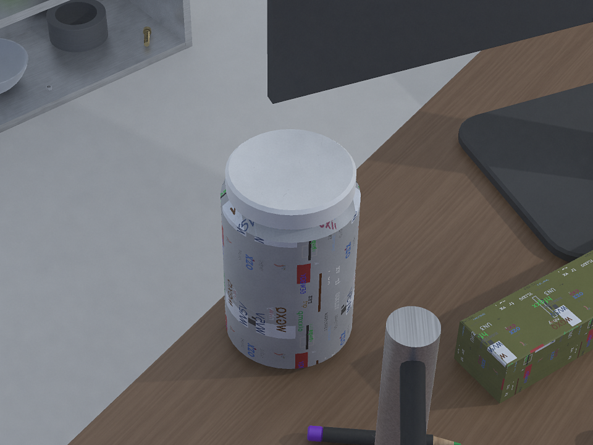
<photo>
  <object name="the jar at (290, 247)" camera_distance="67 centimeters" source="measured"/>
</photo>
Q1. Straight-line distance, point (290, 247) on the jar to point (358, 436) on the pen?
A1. about 12.4 centimeters

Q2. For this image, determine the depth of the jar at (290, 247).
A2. 67 centimeters

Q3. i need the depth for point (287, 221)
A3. about 66.1 centimeters

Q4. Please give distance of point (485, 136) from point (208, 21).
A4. about 142.2 centimeters

